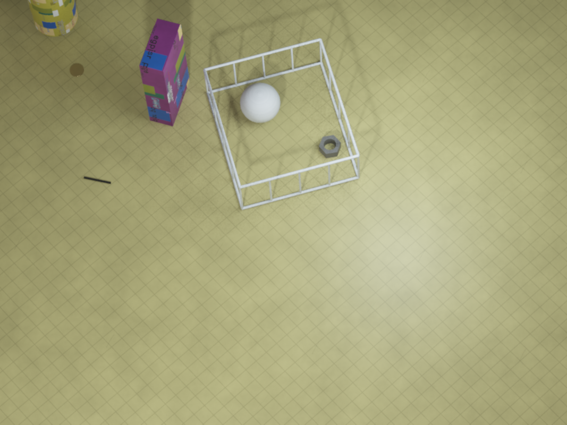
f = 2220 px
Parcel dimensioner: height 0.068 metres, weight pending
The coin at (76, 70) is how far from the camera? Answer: That's 3.75 metres.
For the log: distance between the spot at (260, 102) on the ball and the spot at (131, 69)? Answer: The distance is about 0.25 metres.
